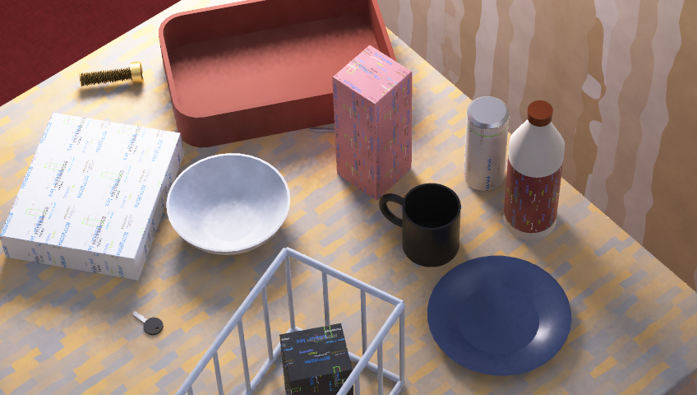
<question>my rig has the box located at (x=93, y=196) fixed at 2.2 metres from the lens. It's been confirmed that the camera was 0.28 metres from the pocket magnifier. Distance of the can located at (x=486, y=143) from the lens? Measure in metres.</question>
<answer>2.17 metres</answer>
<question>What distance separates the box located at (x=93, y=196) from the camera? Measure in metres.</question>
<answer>2.2 metres</answer>
